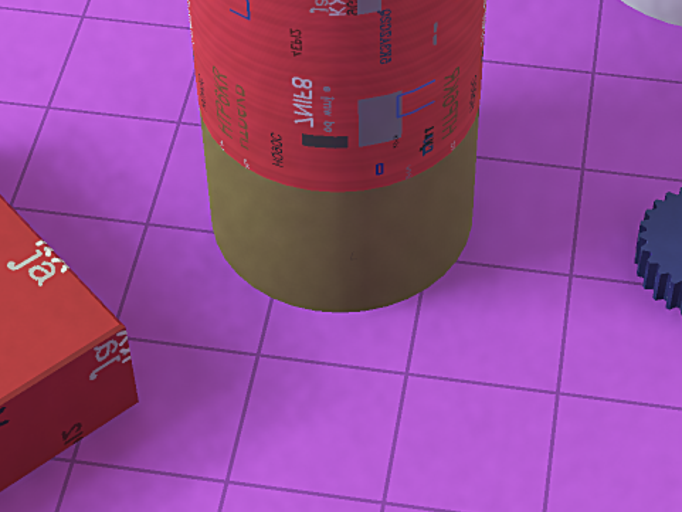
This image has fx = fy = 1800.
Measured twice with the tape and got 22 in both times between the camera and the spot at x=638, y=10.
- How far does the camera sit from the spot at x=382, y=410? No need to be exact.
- 18 in
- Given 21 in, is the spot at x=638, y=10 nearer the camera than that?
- no
